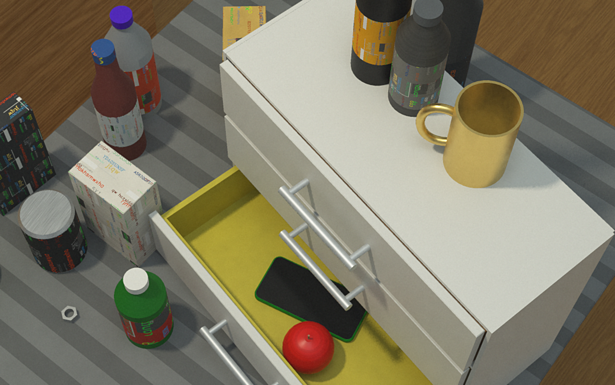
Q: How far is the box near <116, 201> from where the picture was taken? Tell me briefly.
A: 53.7 inches.
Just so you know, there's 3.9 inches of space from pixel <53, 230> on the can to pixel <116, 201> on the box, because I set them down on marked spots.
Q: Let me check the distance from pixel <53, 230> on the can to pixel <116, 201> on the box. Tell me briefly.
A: From what you told me, 3.9 inches.
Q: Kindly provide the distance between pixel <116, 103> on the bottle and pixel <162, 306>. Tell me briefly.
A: I get 11.2 inches.
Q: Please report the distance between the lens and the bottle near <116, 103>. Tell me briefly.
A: Depth: 56.6 inches.
